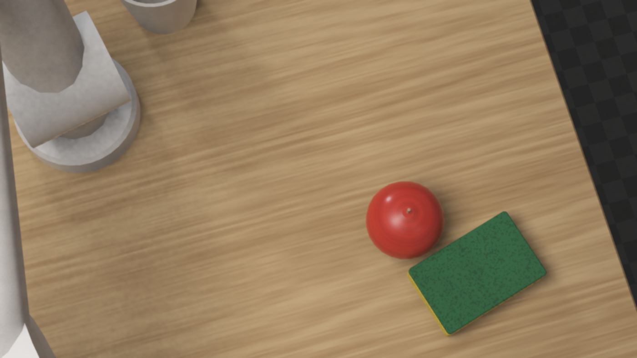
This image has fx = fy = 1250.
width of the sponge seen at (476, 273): 6.9 cm
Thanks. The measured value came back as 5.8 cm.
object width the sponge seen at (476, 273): 5.8 cm
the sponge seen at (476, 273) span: 9.1 cm
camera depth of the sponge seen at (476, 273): 93.7 cm
